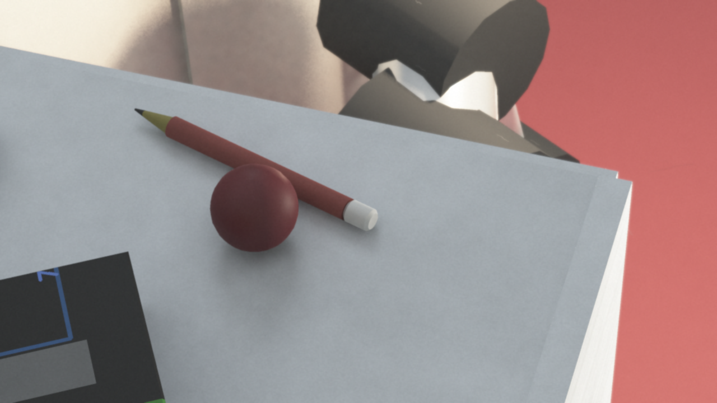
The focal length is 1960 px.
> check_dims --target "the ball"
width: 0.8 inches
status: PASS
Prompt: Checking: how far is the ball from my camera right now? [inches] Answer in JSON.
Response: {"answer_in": 17.6}

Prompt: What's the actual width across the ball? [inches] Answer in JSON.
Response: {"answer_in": 0.8}

